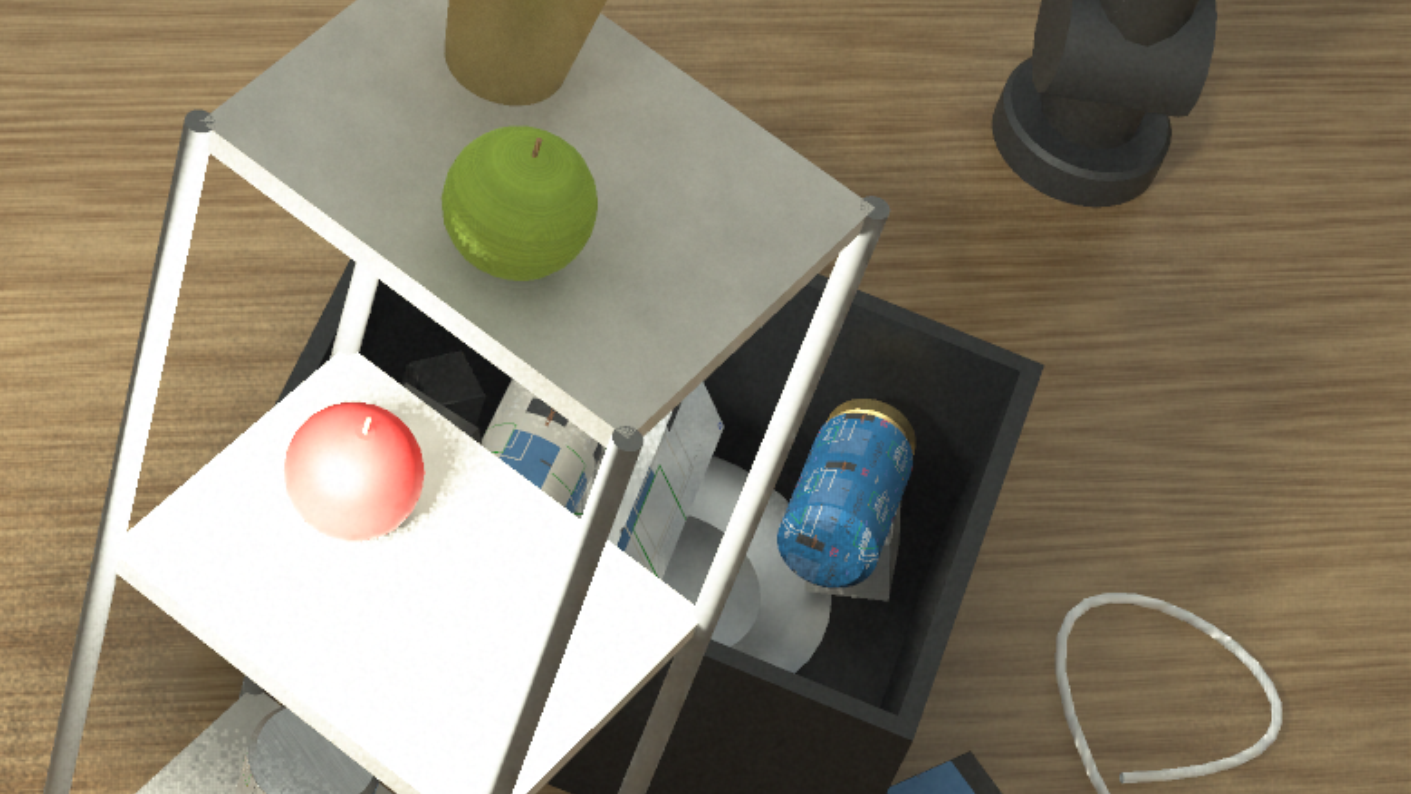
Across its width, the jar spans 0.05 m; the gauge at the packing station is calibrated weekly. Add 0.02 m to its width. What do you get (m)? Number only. 0.07
